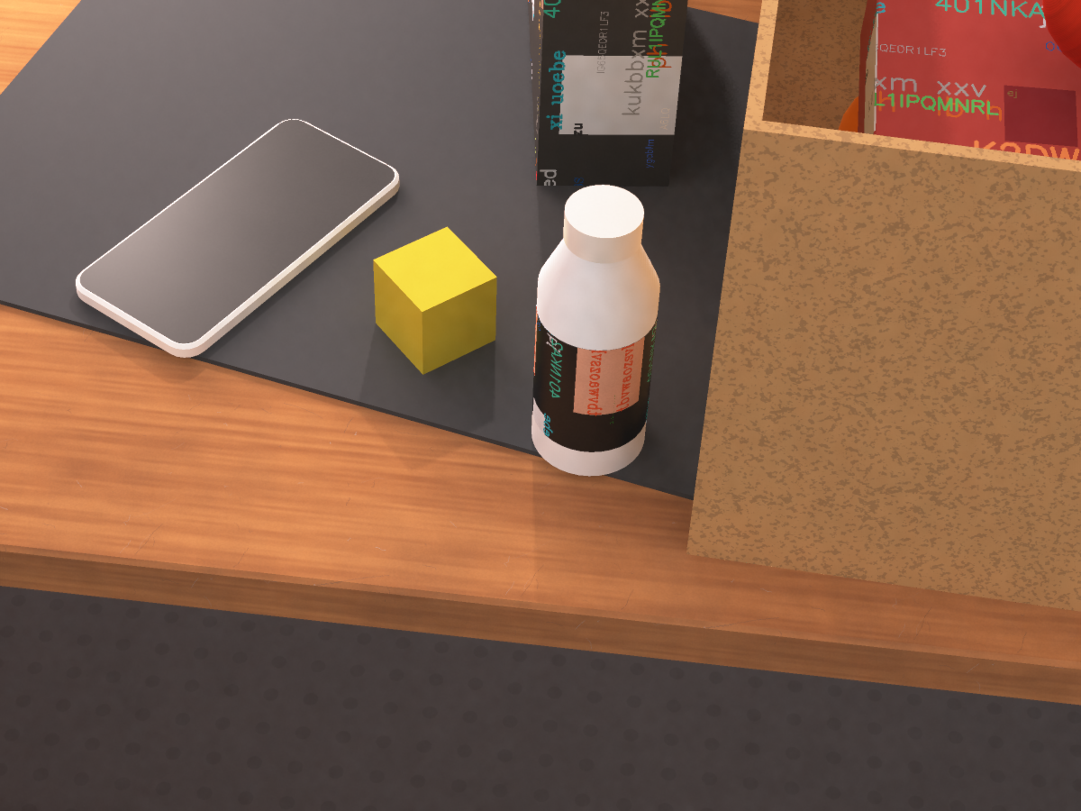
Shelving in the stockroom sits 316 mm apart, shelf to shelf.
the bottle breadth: 47 mm.
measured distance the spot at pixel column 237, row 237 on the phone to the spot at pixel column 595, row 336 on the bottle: 217 mm.
